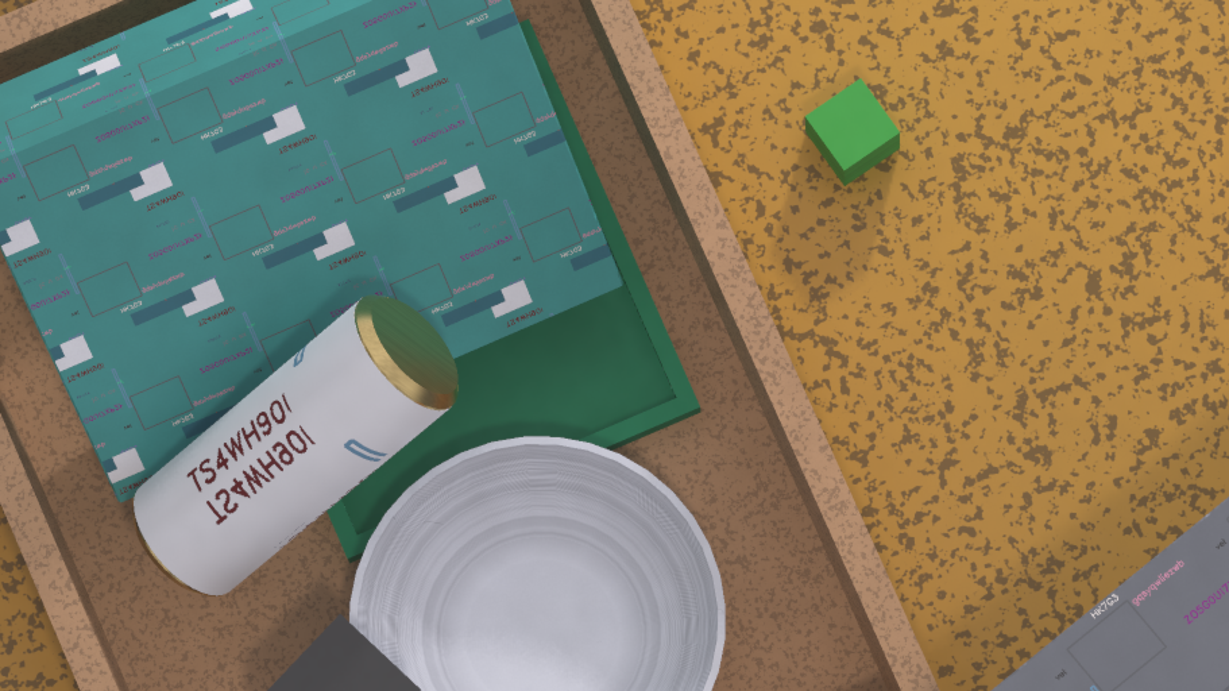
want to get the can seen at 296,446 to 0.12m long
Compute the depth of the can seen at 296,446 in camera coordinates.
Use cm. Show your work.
True span ≈ 14.0 cm
Edge pixels: (157, 564), (433, 329)
Apparent span = √((433 − 157)² + (564 − 329)²) = 362 px
Focal length ≈ 6200 px
Depth = focal length × true span ÷ apparent span = 6200 × 14.0 ÷ 362 = 239.8 cm
